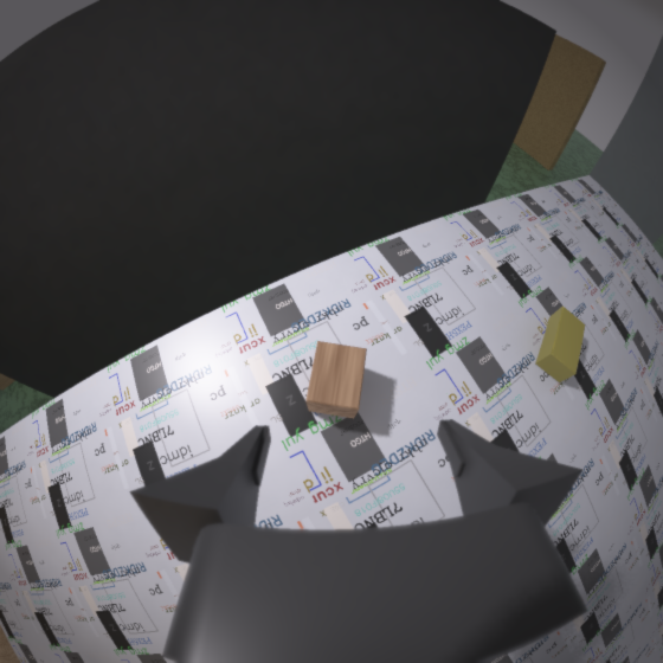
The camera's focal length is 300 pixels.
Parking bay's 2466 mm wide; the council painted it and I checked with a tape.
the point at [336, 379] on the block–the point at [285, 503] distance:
122 mm
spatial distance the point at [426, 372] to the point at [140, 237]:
519 mm
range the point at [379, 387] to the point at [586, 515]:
306 mm
